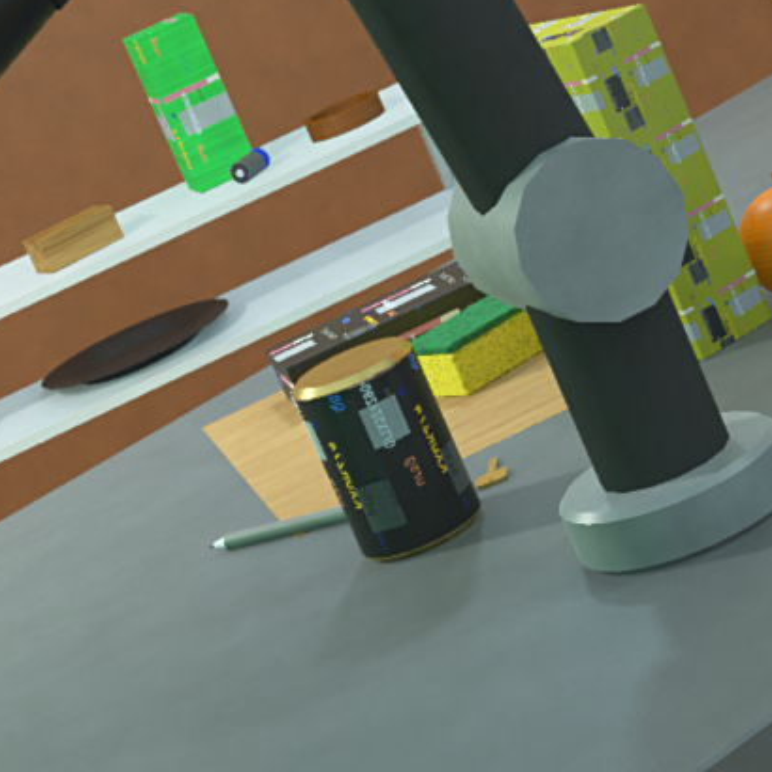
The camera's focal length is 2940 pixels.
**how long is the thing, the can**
approx. 12 centimeters

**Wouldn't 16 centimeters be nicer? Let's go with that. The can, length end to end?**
approx. 12 centimeters

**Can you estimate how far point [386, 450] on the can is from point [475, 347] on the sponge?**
approx. 31 centimeters

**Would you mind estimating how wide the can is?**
approx. 7 centimeters

